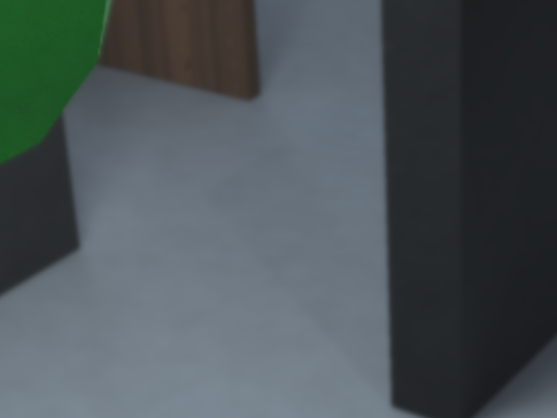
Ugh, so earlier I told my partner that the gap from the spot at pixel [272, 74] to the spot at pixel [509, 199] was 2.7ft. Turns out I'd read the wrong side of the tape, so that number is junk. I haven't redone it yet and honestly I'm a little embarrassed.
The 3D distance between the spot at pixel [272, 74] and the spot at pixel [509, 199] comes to 4.4ft.
